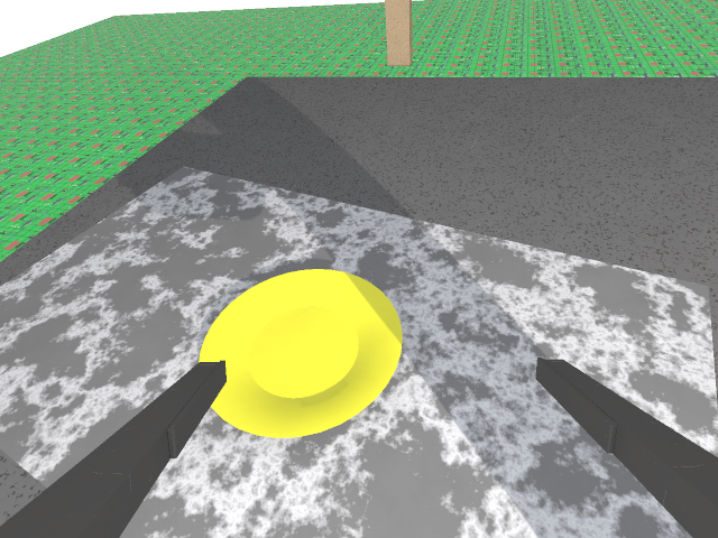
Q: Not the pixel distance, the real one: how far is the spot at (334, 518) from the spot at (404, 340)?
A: About 13.3 centimetres.
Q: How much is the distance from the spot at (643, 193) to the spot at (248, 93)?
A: About 66.4 centimetres.
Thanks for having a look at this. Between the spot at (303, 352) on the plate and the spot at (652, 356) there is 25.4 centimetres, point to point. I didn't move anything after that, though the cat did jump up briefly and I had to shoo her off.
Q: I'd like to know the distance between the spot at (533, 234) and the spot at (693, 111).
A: About 36.7 centimetres.
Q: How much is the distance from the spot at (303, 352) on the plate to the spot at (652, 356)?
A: 25.4 centimetres.
